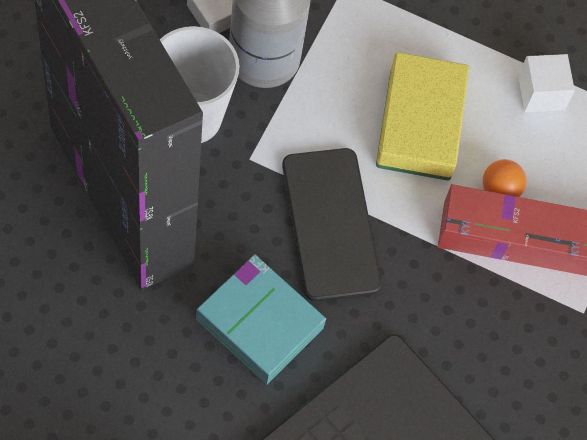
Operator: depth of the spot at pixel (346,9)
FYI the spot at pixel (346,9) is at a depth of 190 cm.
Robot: 190 cm
